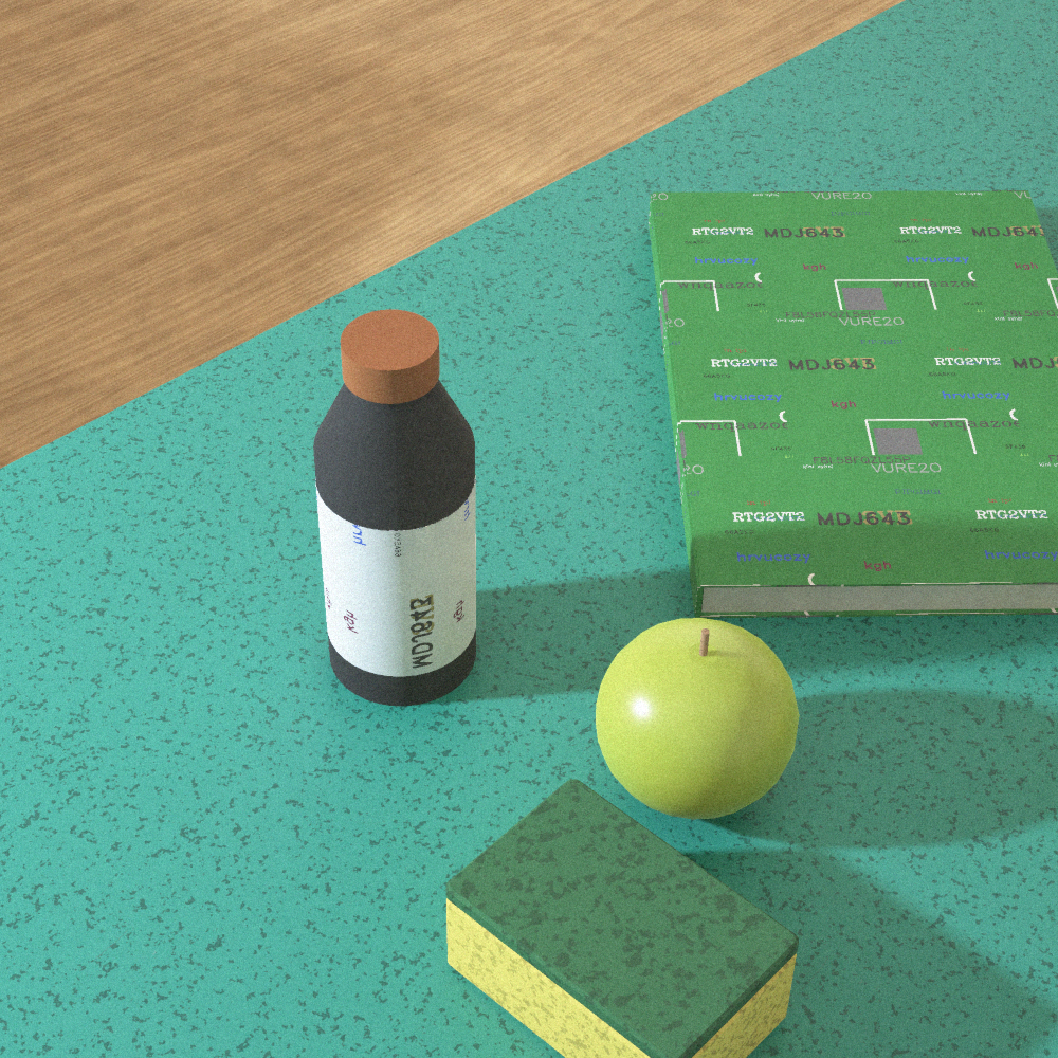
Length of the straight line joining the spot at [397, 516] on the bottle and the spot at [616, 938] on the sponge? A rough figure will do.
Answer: 6 inches.
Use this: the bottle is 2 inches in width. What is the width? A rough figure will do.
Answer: 2 inches.
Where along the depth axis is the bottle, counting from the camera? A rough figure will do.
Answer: 26 inches.
